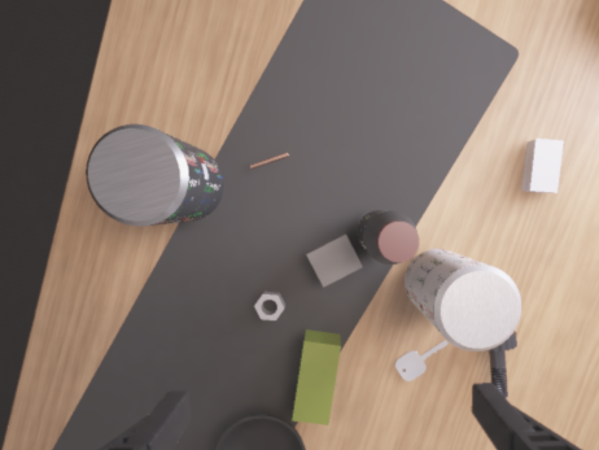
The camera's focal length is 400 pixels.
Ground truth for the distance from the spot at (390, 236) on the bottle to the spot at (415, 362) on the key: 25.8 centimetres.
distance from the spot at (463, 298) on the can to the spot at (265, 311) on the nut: 27.9 centimetres
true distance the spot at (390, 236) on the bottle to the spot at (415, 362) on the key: 25.8 centimetres
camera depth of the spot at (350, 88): 54.8 centimetres
